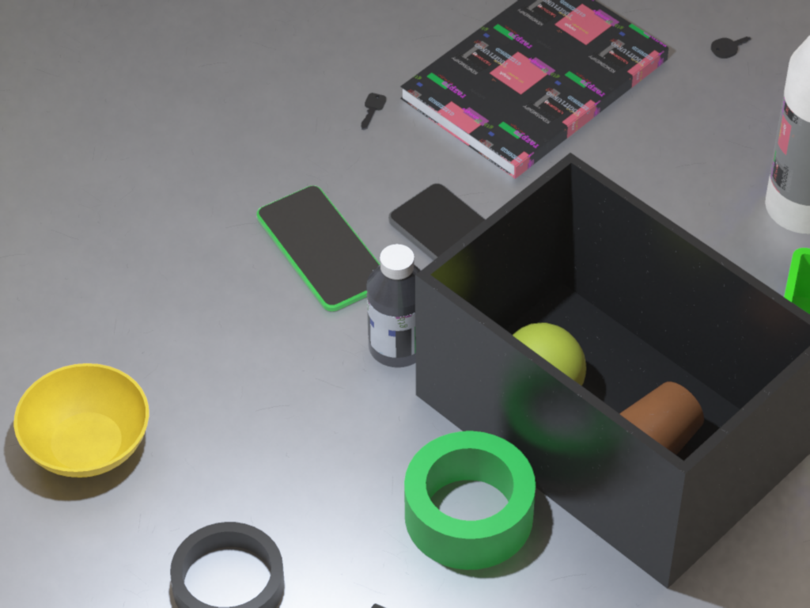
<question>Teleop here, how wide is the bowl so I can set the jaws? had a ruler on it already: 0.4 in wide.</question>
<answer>I think there's been a mix-up: it looks like 0.4 ft, not 0.4 in.</answer>
